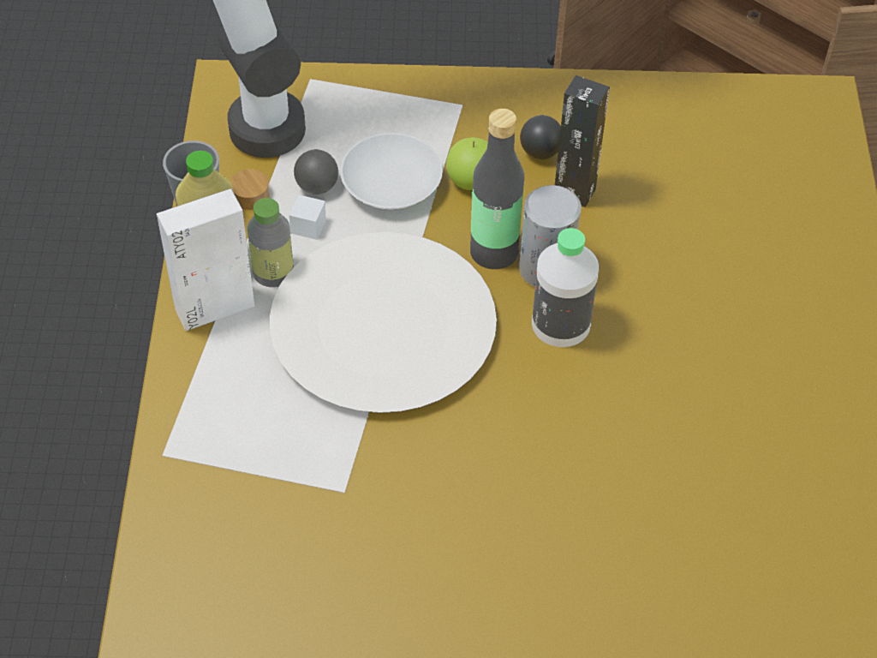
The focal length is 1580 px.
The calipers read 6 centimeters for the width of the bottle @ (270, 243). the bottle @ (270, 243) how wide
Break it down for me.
Physical span ≈ 6.0 cm (your figure)
There's nothing to calculate: the width is 6.0 cm.
